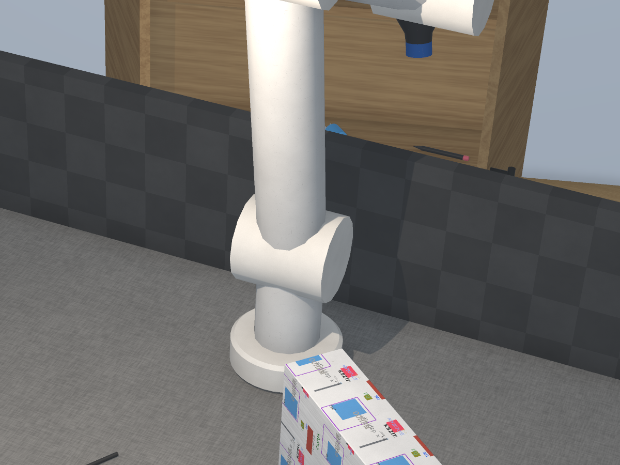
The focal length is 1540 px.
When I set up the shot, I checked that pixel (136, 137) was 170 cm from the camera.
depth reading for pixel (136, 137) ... 170 cm
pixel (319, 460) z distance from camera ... 132 cm
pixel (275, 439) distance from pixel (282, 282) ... 15 cm
